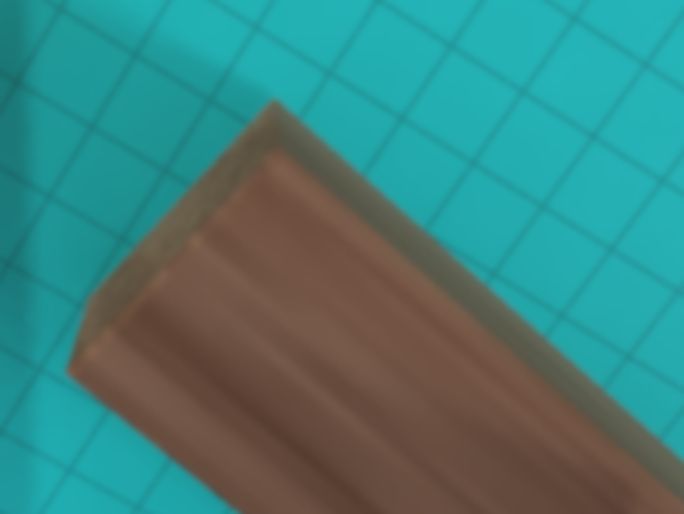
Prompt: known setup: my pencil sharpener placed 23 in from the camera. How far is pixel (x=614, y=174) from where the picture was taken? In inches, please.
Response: 5.7 in.

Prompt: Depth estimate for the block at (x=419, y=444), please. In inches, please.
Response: 5.1 in.

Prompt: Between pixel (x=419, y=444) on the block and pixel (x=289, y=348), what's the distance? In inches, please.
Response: 0.6 in.

